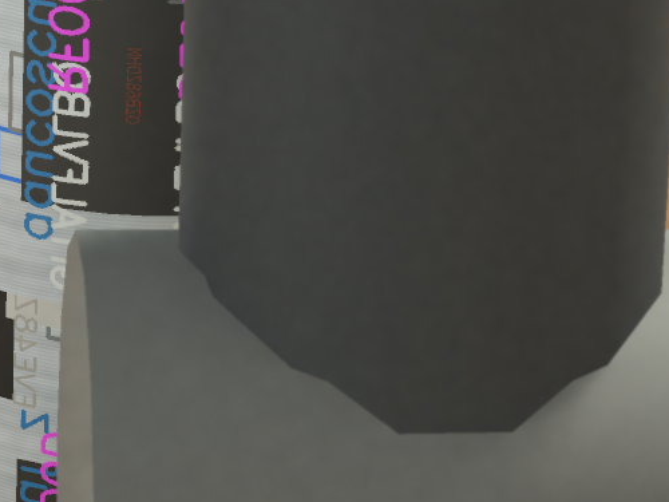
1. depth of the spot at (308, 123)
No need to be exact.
roughly 0.34 metres
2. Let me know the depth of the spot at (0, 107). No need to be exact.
roughly 0.46 metres
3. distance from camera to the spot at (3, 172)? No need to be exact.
roughly 0.46 metres
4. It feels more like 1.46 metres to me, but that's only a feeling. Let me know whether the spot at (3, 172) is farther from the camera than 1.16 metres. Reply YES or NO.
NO
